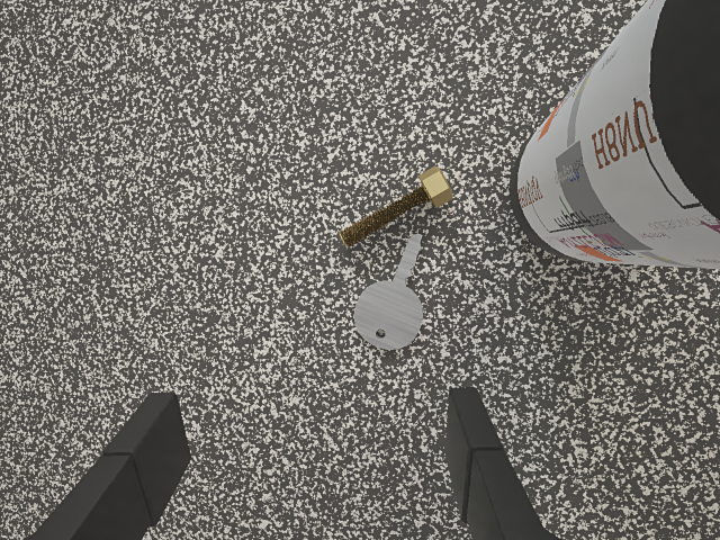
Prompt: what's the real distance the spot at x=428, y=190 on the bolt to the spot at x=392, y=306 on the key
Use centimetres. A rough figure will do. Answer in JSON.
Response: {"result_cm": 5}

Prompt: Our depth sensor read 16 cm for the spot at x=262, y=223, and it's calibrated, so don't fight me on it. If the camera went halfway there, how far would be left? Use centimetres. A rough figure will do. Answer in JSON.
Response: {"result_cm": 8}

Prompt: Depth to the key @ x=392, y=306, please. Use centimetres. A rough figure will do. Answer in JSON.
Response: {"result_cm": 15}

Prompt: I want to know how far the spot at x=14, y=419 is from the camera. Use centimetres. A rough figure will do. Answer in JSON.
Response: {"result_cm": 19}

